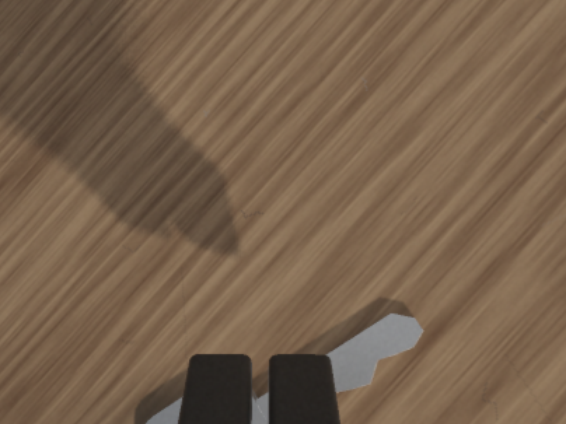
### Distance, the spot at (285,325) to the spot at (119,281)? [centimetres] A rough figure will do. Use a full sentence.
The spot at (285,325) and the spot at (119,281) are 4 cm apart.

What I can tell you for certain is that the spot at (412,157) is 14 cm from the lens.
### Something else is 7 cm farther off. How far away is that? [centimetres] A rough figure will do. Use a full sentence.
That comes to 21 cm.

